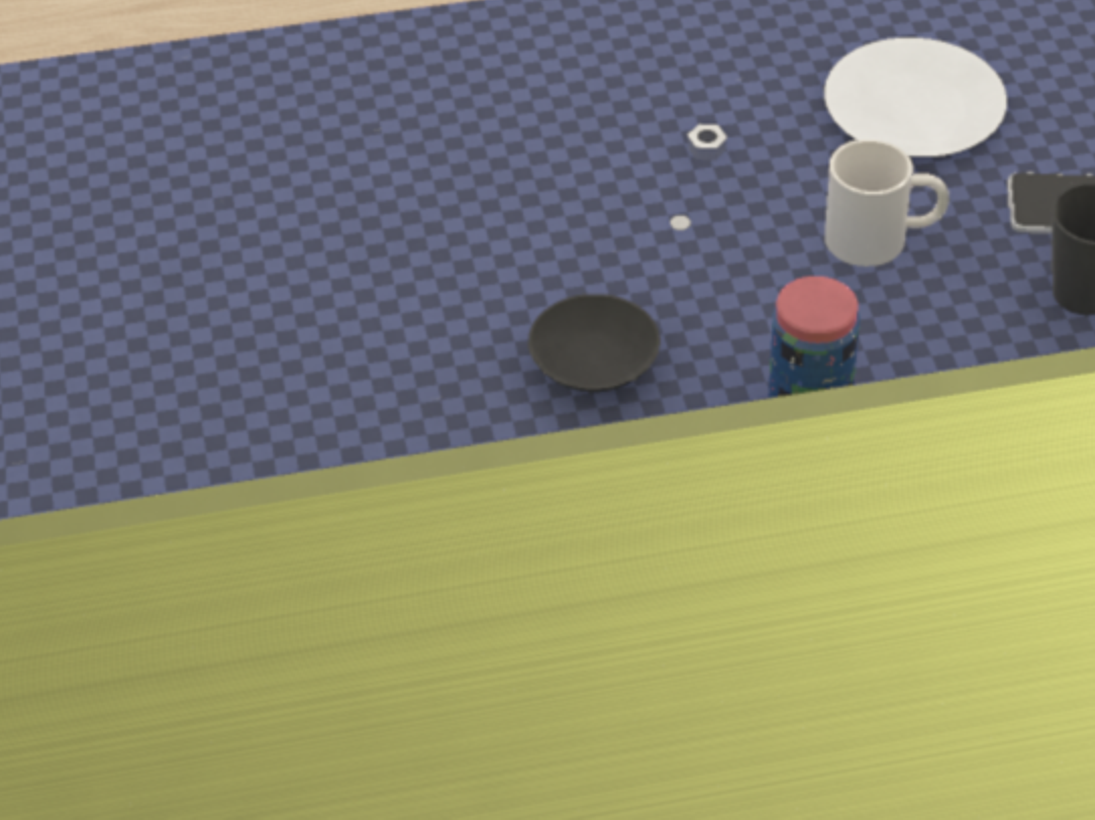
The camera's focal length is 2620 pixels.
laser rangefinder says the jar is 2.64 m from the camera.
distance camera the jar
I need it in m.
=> 2.64
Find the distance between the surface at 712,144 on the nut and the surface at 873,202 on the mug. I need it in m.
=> 0.26
